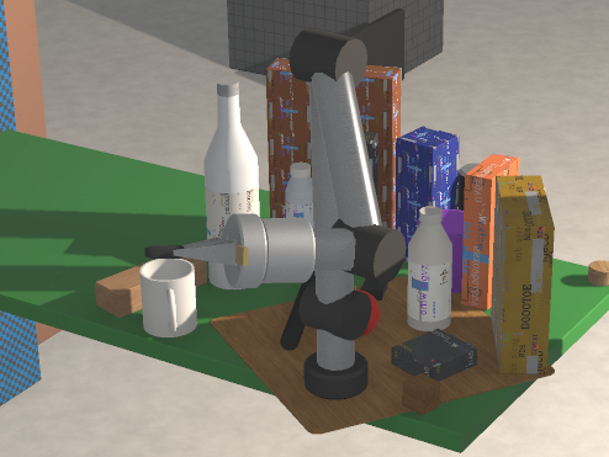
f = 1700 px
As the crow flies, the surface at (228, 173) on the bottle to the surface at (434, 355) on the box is 0.4 metres.
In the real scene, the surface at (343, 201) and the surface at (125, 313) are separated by 0.6 metres, point to point.
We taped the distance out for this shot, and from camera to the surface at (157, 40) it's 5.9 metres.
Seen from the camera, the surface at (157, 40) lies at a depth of 5.9 metres.
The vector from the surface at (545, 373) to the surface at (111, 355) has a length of 1.8 metres.
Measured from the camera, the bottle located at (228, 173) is 2.4 metres away.
